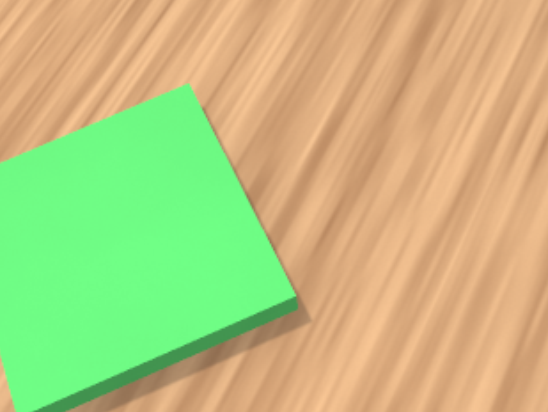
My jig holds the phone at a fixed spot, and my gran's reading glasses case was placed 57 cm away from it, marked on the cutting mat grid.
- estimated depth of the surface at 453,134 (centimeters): 21.7
